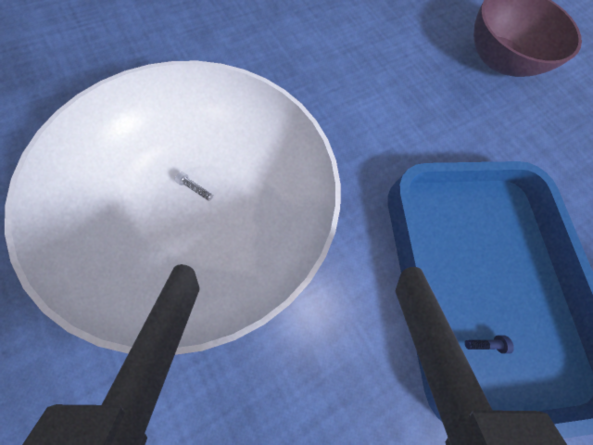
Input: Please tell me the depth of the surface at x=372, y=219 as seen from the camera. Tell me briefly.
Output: 21.2 cm from the camera.
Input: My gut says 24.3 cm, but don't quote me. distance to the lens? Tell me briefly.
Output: The camera is 21.2 cm from the surface at x=372, y=219.
